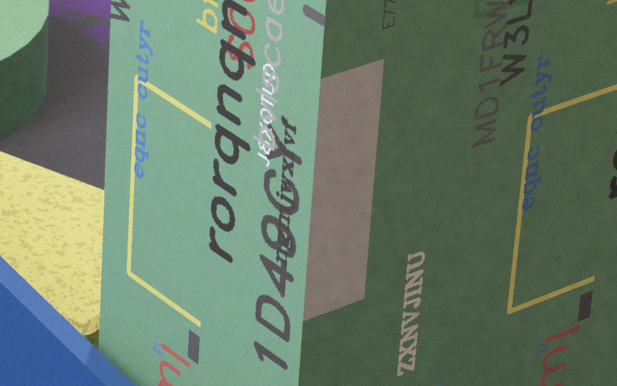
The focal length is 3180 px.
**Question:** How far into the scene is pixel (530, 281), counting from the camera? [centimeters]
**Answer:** 60.8 cm

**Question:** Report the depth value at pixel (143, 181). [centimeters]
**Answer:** 59.8 cm

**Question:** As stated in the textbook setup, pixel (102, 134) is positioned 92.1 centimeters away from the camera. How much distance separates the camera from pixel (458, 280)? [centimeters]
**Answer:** 64.1 cm

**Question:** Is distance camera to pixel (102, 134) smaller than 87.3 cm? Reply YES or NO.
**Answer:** NO

